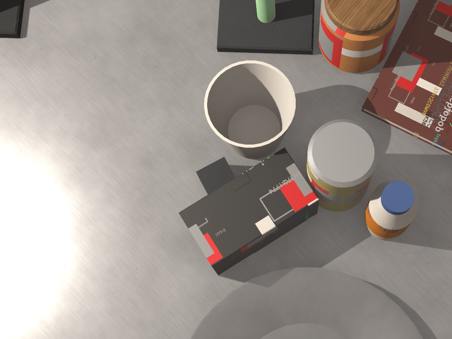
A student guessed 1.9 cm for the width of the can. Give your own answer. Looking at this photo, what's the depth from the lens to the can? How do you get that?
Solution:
Physical size ≈ 6.3 cm
Edges: (307, 154), (372, 176)
Size in pixels = √((372 − 307)² + (176 − 154)²) = 69 px
Focal length ≈ 840 px
Depth = focal length × physical size / size in pixels = 840 × 6.3 / 69 = 76.7 cm
